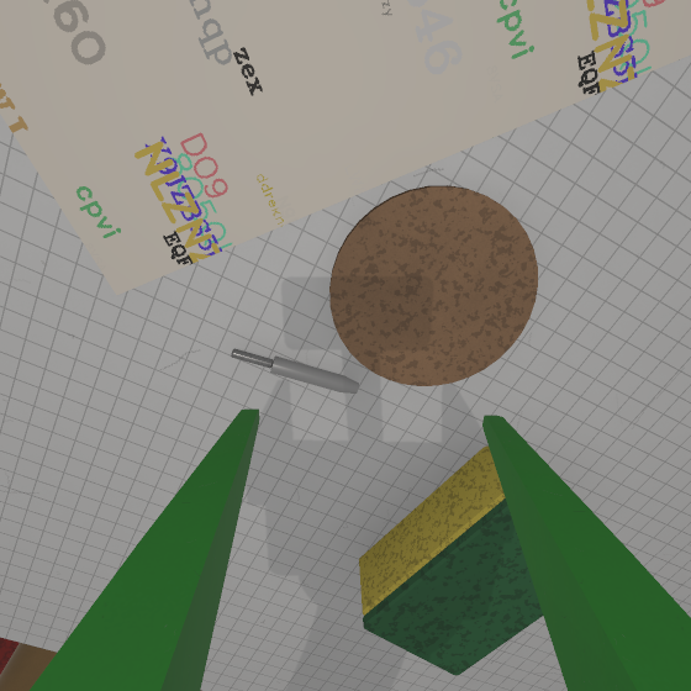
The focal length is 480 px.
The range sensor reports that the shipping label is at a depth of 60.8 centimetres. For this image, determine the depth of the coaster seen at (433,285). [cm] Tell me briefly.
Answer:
Looks like 19.4 cm.
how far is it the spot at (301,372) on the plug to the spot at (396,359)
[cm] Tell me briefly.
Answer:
It's about 4.2 cm.
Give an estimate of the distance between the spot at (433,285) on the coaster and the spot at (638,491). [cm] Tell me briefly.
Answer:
About 16.4 cm.
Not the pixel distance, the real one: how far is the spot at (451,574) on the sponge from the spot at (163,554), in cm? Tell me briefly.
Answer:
That's roughly 16.2 cm.
